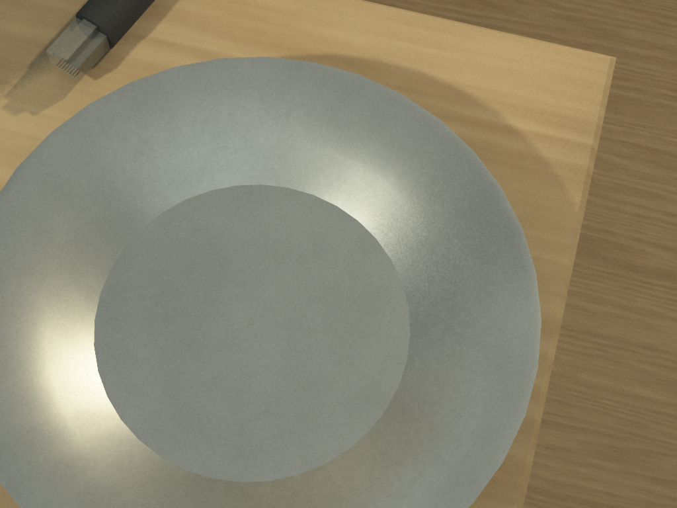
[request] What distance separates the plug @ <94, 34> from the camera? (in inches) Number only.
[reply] 15.7
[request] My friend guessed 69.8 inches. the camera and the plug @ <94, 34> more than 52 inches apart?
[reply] no
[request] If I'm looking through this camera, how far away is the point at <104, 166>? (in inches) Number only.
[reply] 14.9
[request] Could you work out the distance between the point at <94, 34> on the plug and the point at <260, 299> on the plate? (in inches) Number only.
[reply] 3.9
